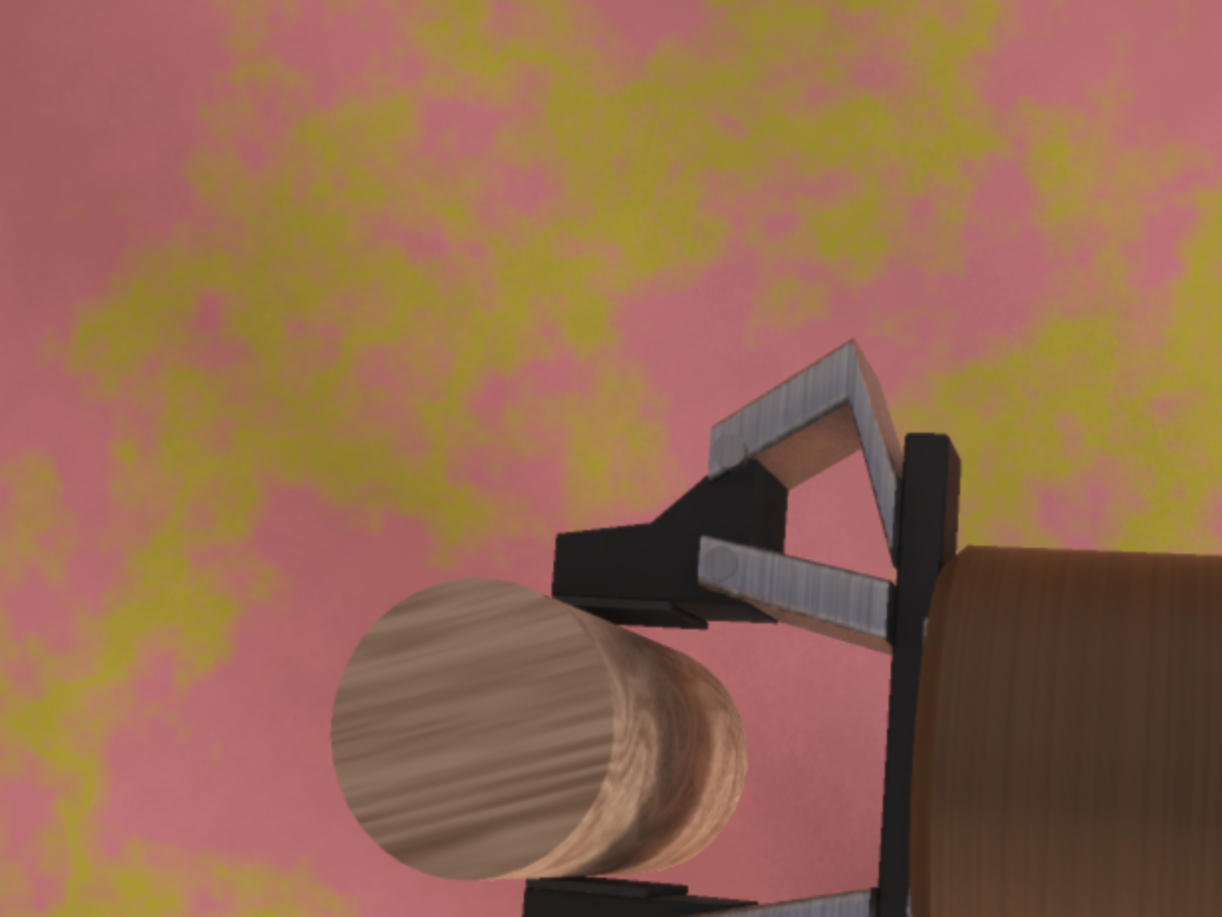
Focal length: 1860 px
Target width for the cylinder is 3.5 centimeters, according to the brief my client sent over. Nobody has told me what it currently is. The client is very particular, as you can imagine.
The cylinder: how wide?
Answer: 3.4 centimeters
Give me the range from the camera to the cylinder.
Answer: 22.2 centimeters
